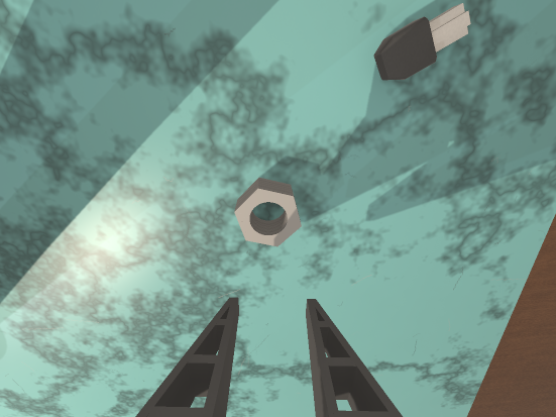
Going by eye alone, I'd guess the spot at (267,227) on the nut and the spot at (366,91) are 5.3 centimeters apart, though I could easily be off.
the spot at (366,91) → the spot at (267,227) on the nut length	8.7 centimeters
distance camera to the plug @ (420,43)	10.8 centimeters
